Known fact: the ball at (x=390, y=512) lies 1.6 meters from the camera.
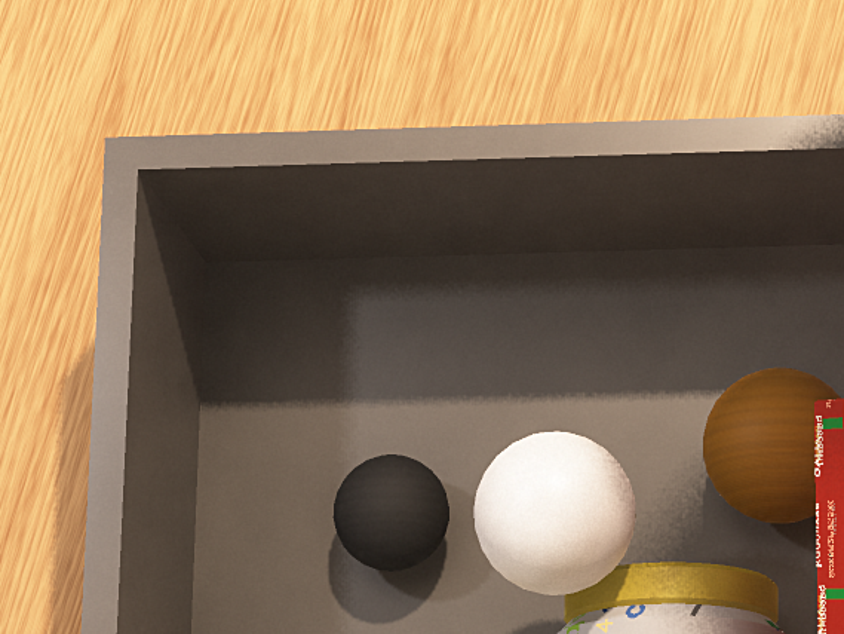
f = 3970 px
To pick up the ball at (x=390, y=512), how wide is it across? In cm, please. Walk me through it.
Distance = 160.0 cm (given)
Edge pixels: (334, 512), (448, 512)
Span in pixels = 448 - 334 = 114 px
Actual span = distance · span in pixels / focal length = 160.0 · 114 / 3970 = 4.6 cm
